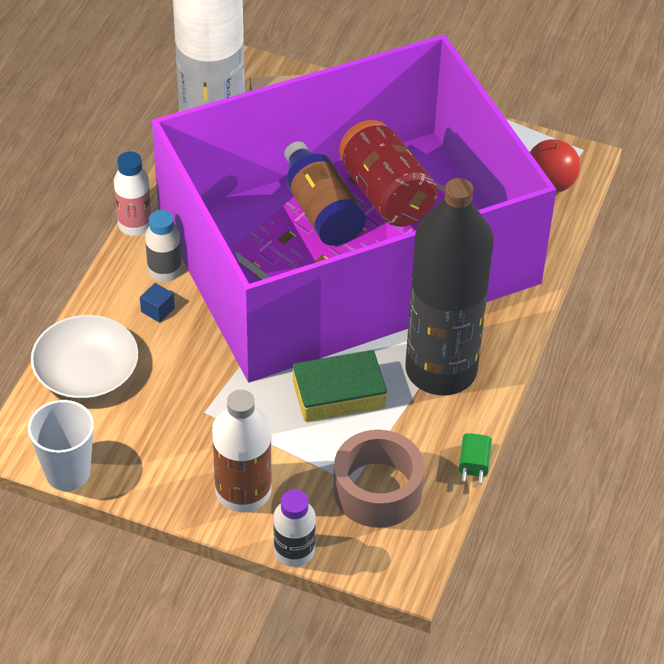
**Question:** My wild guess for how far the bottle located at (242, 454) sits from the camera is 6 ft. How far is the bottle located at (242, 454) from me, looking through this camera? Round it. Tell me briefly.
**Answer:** The depth of the bottle located at (242, 454) is 7 ft.

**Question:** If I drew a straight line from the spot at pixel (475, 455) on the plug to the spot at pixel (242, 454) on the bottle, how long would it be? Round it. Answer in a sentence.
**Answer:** Between the spot at pixel (475, 455) on the plug and the spot at pixel (242, 454) on the bottle, the distance is 1 ft.

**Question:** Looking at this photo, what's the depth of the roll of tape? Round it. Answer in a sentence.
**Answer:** The z-distance from the camera to the roll of tape is 7 ft.

